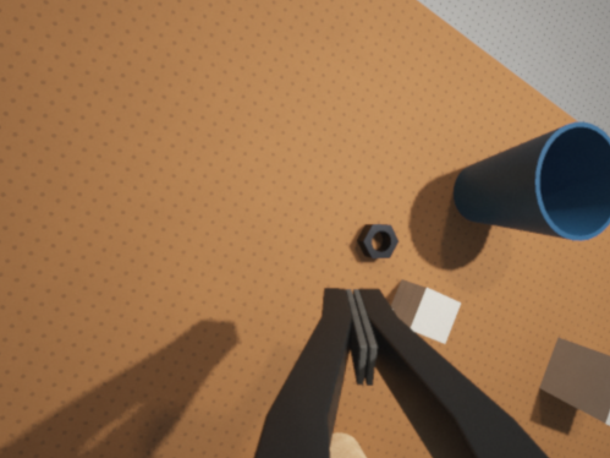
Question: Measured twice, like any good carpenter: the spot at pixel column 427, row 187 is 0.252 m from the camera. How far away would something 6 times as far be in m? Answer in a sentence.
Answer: It works out to 1.512 m.

